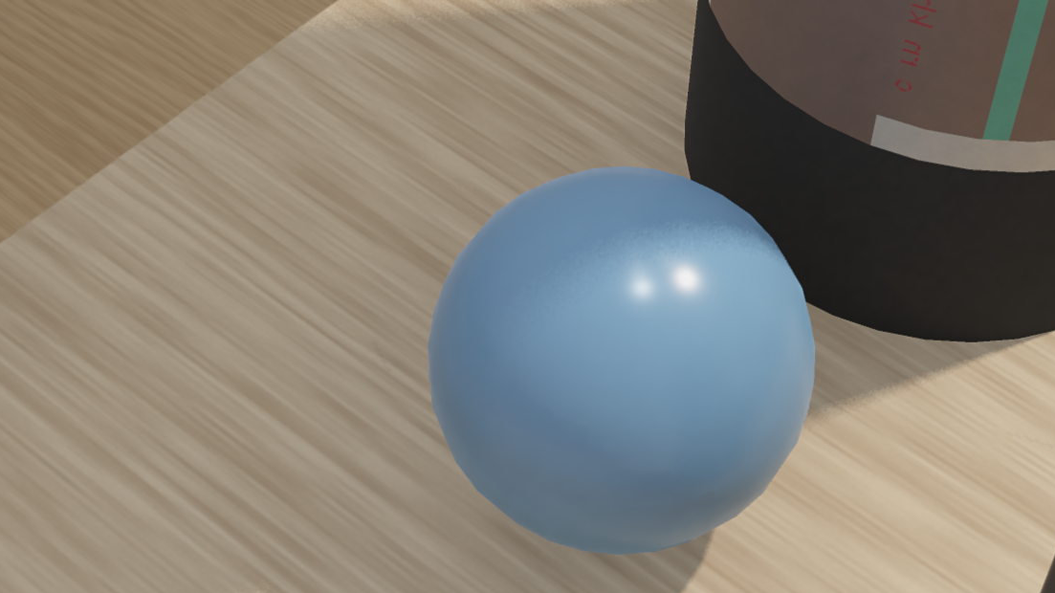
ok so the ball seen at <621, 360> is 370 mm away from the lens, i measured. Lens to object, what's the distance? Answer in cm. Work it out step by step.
Depth ≈ 37.0 cm (given)
So the depth is 37.0 cm.
